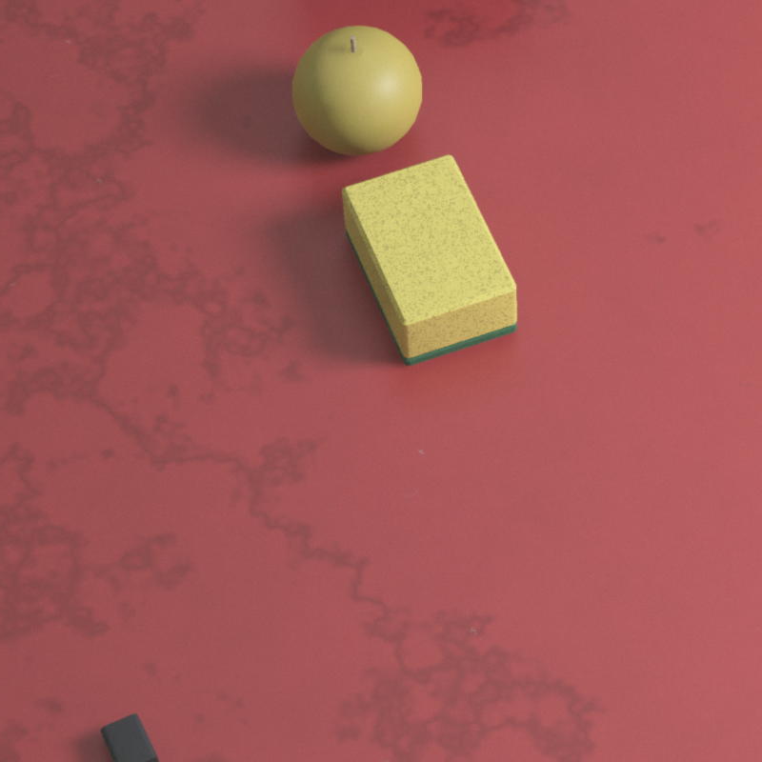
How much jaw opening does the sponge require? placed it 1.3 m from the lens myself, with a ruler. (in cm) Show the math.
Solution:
Depth = 130.0 cm, as given
Edges: (370, 286), (490, 232)
Apparent size = √((490 - 370)² + (286 - 232)²) = 132 px
Focal length ≈ 2590 px
Physical size = depth × apparent size / focal length = 130.0 × 132 / 2590 = 6.6 cm
